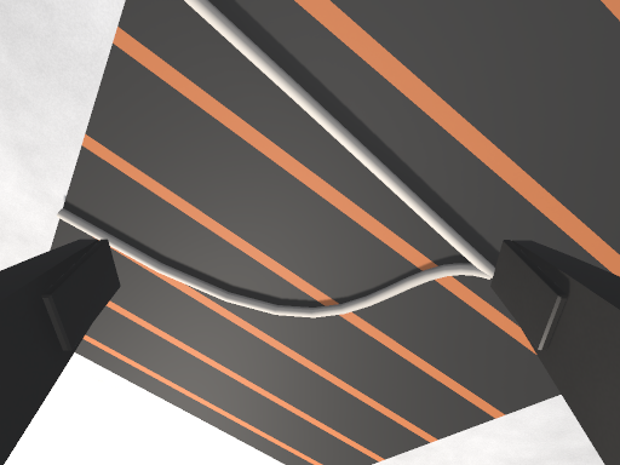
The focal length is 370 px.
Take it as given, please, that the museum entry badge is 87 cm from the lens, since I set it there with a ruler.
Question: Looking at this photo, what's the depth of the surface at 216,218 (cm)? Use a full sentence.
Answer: The camera is separated from the surface at 216,218 by 17.2 cm.

